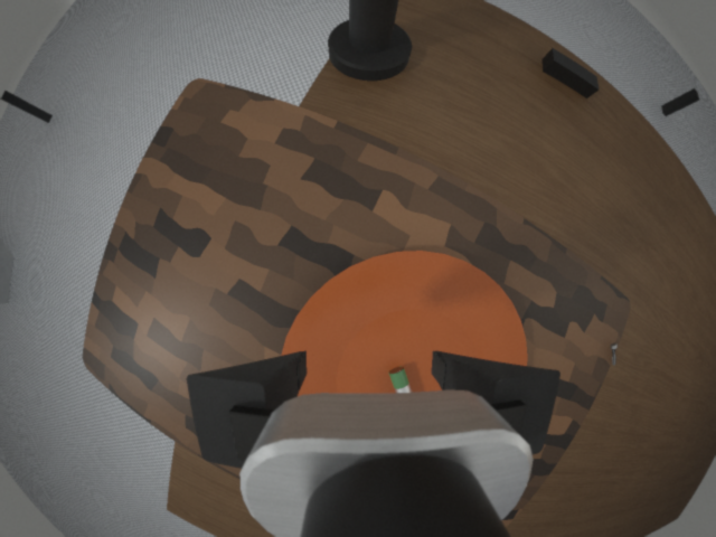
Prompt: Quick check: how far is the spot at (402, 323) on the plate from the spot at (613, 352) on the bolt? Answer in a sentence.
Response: Measured point to point, the spot at (402, 323) on the plate and the spot at (613, 352) on the bolt are 11.5 inches apart.

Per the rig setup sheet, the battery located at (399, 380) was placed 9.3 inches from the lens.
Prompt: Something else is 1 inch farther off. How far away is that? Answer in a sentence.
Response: It works out to 10.3 inches.

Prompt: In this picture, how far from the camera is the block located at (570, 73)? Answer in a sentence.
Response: Along the camera's viewing axis, the block located at (570, 73) is 9.5 inches out.

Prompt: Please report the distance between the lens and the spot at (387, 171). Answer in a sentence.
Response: The depth of the spot at (387, 171) is 10.1 inches.

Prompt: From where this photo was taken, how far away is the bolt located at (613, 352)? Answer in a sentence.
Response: The range from the camera to the bolt located at (613, 352) is 10.1 inches.

